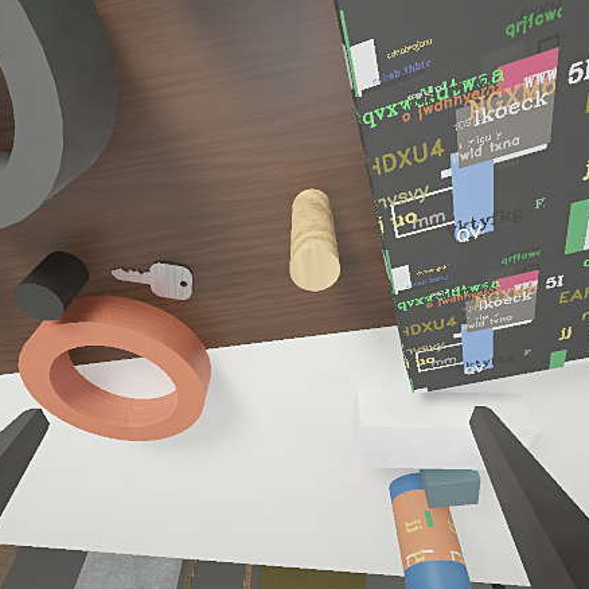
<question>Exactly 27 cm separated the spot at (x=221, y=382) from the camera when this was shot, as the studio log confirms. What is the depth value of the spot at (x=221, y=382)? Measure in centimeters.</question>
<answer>27 cm</answer>
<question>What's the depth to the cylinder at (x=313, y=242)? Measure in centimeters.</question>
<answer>about 14.6 cm</answer>
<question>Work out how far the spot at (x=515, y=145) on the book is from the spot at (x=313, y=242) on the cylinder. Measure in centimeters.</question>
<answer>about 8.7 cm</answer>
